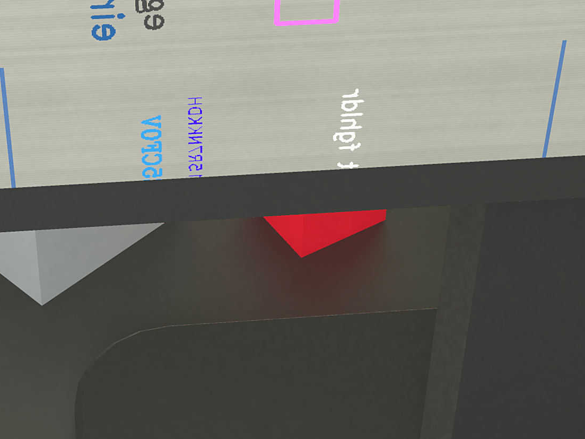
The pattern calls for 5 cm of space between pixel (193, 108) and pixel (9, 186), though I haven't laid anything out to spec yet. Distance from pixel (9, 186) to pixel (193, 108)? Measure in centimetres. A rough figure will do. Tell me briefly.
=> About 4 cm apart.
